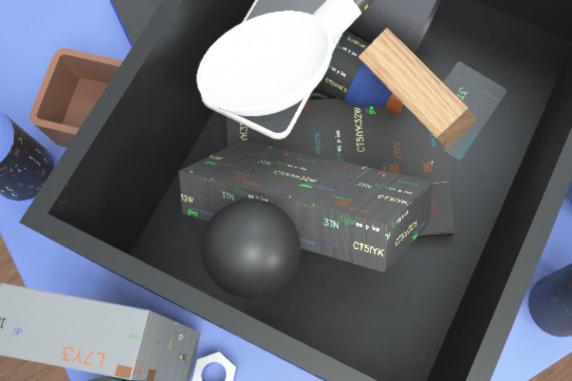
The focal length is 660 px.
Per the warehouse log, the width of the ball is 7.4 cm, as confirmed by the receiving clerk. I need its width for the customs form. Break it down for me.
Real size = 7.4 cm (from the question)
Answer: 7.4 cm
